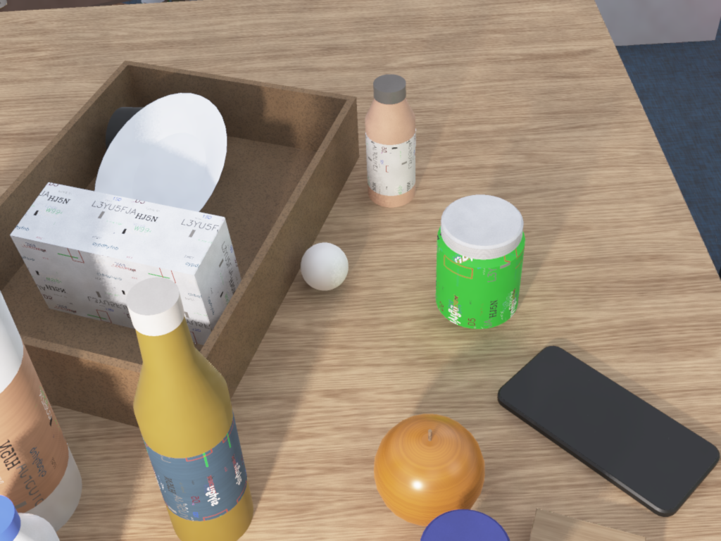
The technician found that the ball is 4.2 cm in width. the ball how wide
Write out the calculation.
Physical span ≈ 4.2 cm (your figure)
So the width is 4.2 cm.
